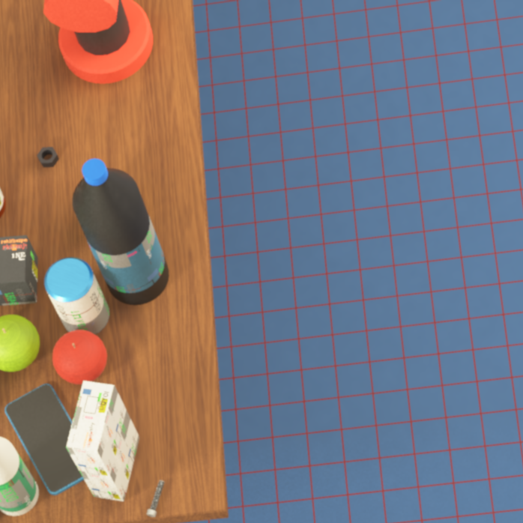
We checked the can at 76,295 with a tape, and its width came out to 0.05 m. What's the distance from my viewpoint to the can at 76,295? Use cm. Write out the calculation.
Actual span = 5.0 cm, as given
Endpoints: (56, 307), (98, 286)
Span in pixels = sqrt((98 - 56)^2 + (307 - 286)^2) = 47 px
Focal length: about 2220 px
Depth = focal length * actual span / span in pixels = 2220 * 5.0 / 47 = 236.2 cm
